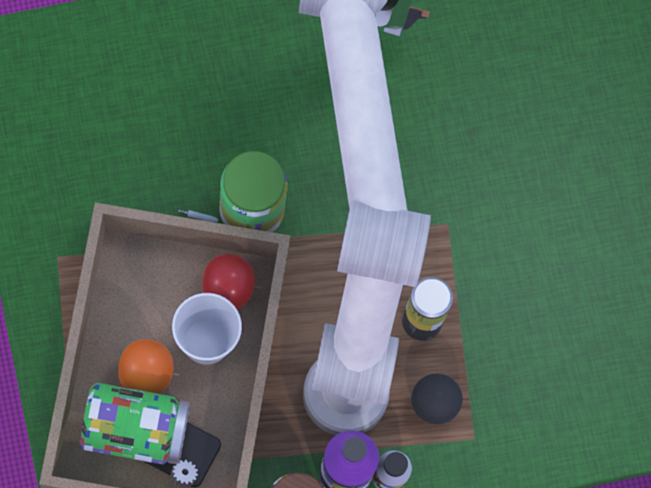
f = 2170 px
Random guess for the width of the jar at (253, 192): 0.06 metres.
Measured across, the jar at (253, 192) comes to 0.08 metres.
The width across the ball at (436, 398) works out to 0.07 metres.
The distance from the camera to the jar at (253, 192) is 2.79 metres.
